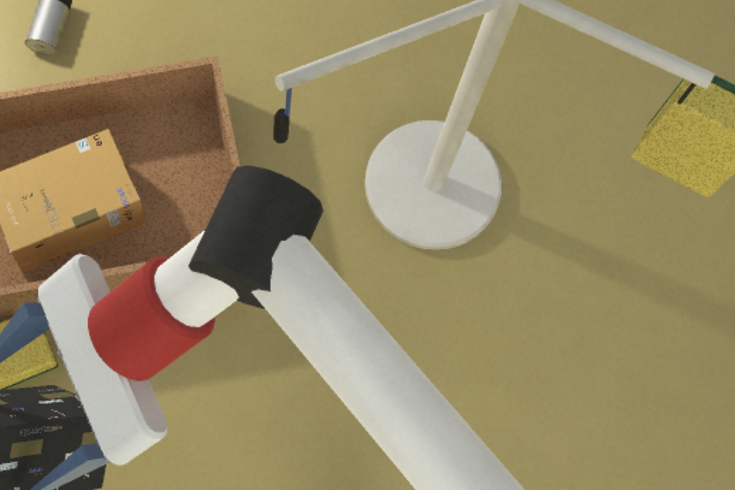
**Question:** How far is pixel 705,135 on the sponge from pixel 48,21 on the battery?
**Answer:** About 660 mm, straight-line.

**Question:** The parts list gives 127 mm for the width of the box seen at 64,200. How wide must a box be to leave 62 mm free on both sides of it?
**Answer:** Going by the figure you gave, it's 251 mm.

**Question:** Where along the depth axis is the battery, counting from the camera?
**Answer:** 1246 mm from the camera.

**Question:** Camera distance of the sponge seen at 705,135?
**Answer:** Depth: 893 mm.

